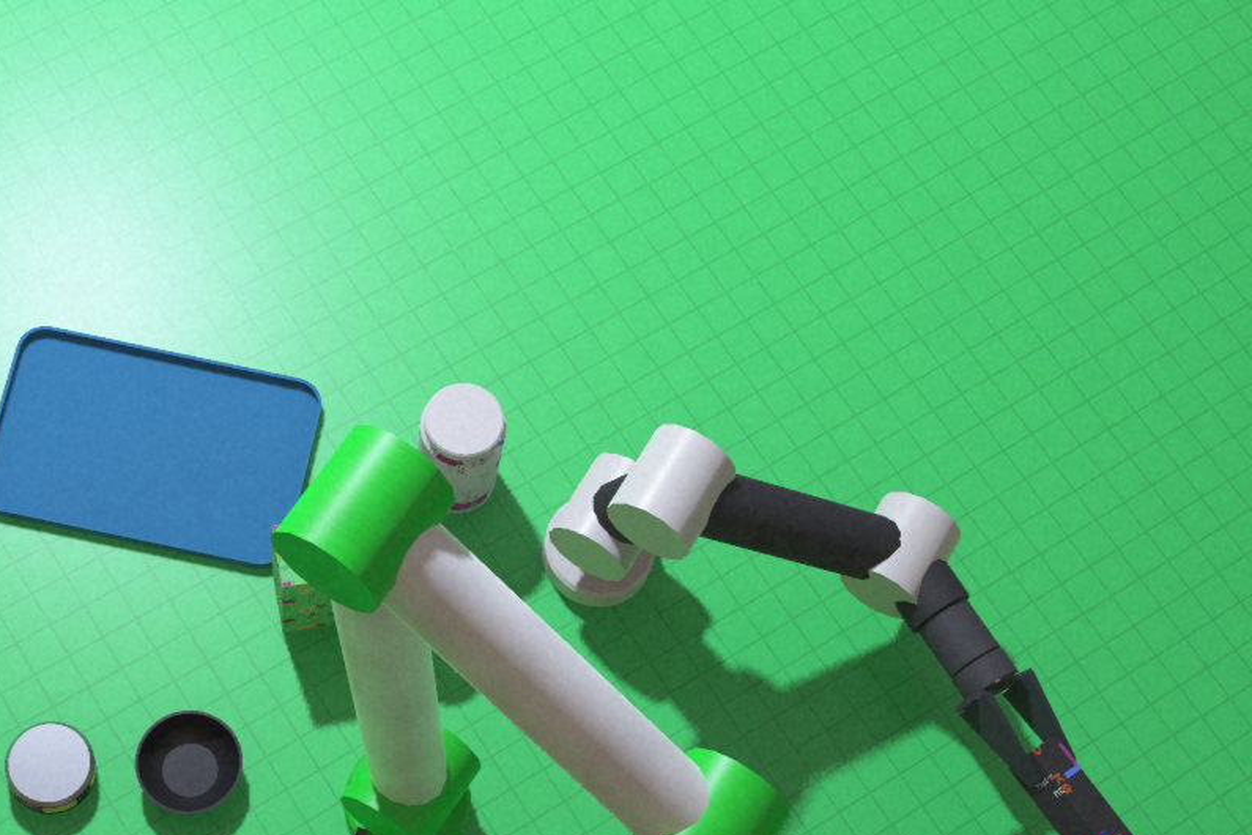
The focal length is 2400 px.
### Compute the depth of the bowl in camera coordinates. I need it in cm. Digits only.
233

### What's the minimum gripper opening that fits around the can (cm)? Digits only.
8

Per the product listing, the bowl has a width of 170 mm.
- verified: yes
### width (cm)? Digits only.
17

